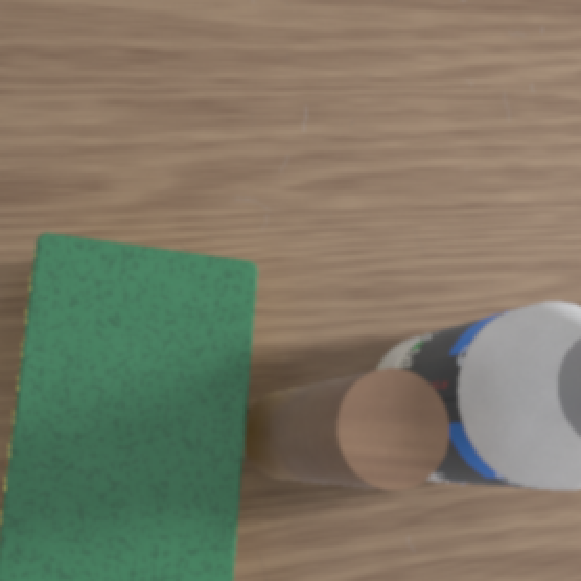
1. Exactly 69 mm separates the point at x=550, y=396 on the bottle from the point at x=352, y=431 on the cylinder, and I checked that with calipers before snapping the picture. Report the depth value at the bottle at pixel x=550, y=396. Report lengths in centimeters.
Approx. 29.9 cm
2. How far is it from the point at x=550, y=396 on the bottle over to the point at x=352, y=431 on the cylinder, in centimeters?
6.9 cm
